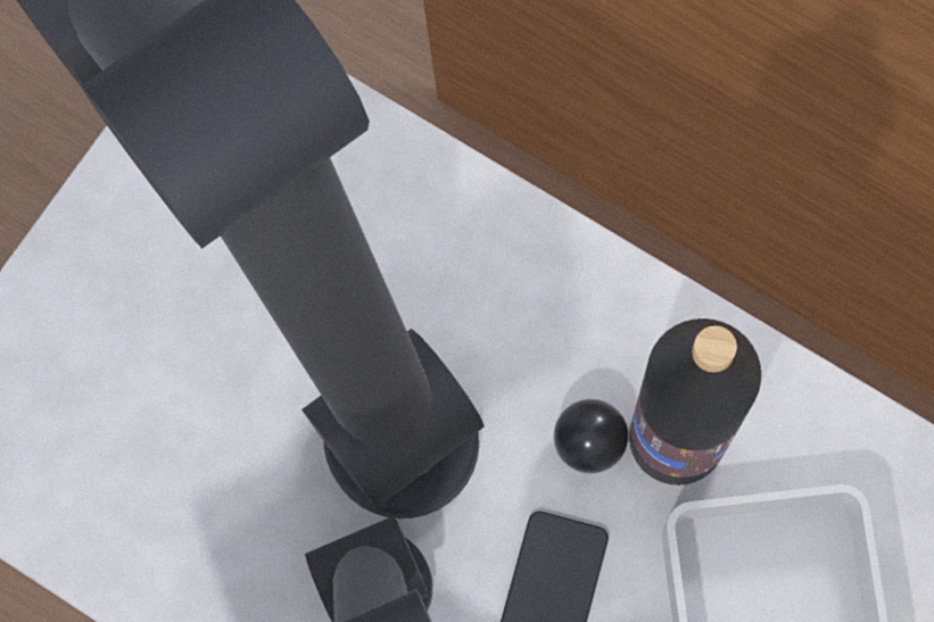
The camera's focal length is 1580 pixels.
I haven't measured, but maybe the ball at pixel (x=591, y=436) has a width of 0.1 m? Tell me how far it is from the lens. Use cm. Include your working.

Real span ~ 6.4 cm
Endpoints: (564, 410), (616, 462)
Span in the image = sqrt((616 - 564)**2 + (462 - 410)**2) = 74 px
Distance = focal length * real span / span in the image = 1580 * 6.4 / 74 = 136.6 cm
